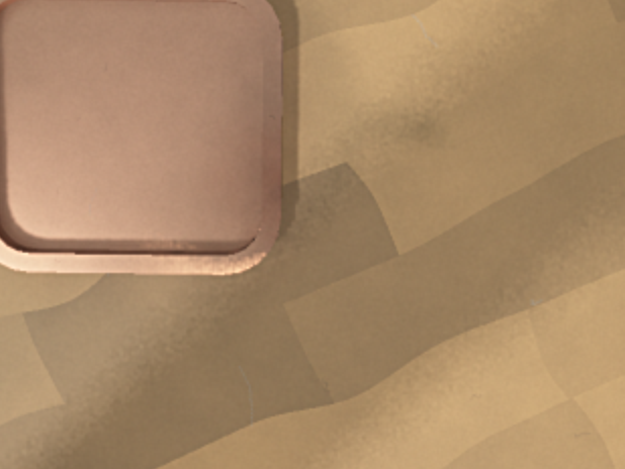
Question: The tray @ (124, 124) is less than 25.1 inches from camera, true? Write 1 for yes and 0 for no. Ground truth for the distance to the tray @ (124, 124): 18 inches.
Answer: 1

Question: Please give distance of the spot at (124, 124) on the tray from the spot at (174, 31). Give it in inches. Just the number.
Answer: 1.8

